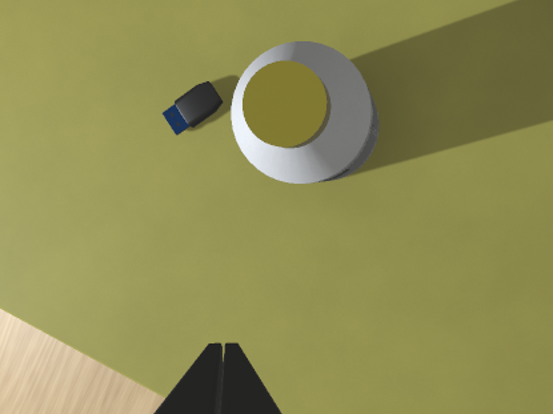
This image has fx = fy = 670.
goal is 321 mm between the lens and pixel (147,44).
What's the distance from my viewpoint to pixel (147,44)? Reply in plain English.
The camera sees pixel (147,44) at a depth of 363 mm.
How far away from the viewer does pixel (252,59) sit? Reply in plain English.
The depth at pixel (252,59) is 352 mm.
